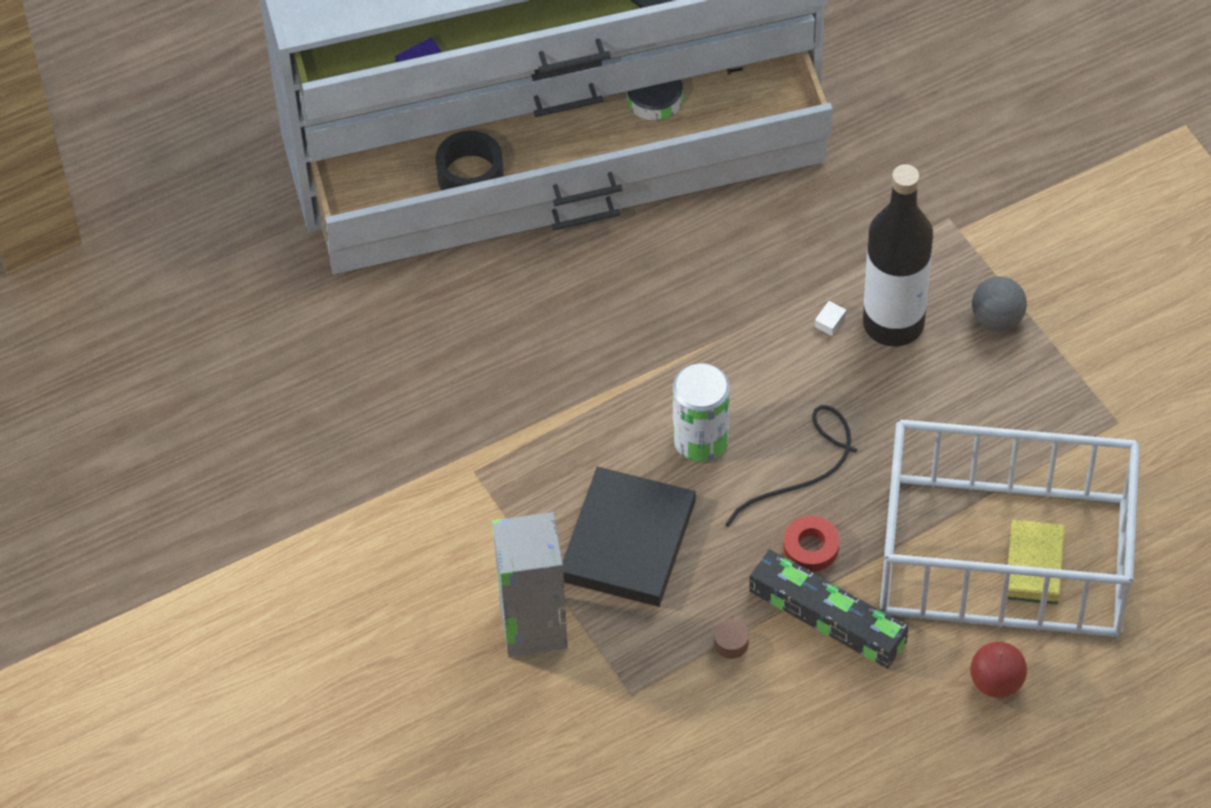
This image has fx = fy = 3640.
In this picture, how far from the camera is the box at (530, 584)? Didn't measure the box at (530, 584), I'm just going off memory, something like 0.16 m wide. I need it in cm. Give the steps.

Real size ~ 7.2 cm
Edge pixels: (499, 587), (563, 581)
Size in the image = sqrt((563 - 499)**2 + (587 - 581)**2) = 64 px
Depth = focal length * real size / size in the image = 3640 * 7.2 / 64 = 409.5 cm
